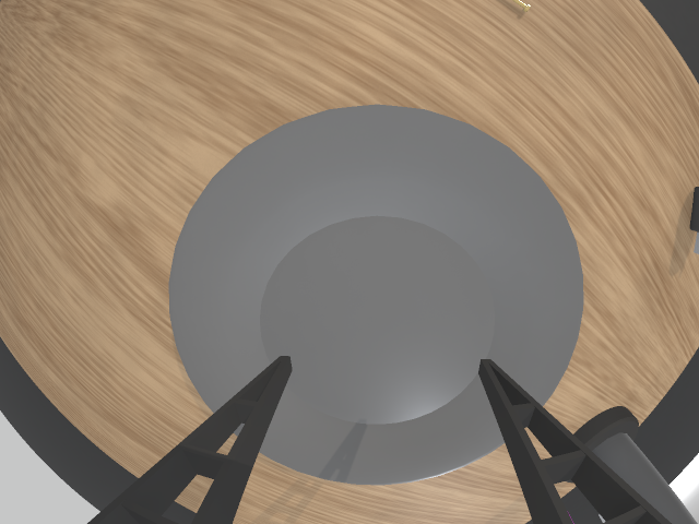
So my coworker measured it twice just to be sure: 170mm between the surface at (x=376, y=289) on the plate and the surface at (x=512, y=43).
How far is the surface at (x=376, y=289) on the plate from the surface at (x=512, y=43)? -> 170mm.
